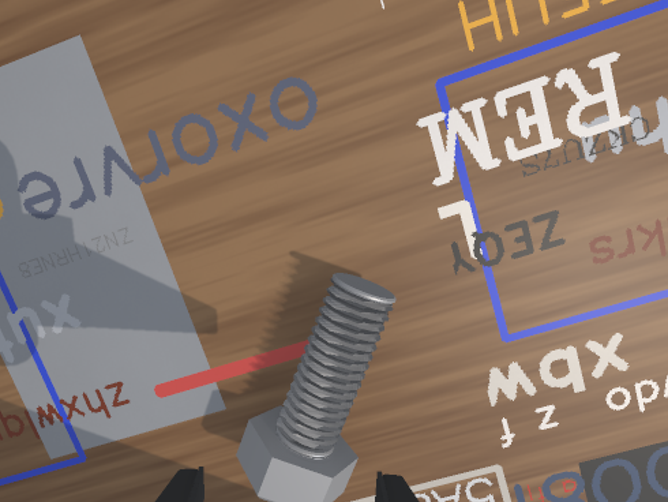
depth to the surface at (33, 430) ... 7 inches
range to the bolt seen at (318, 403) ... 6 inches
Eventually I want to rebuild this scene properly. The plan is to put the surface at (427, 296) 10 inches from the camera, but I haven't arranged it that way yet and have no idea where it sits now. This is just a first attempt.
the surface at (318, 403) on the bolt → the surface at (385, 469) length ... 2 inches
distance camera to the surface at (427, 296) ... 7 inches
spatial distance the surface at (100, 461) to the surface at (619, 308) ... 7 inches
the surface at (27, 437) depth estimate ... 7 inches
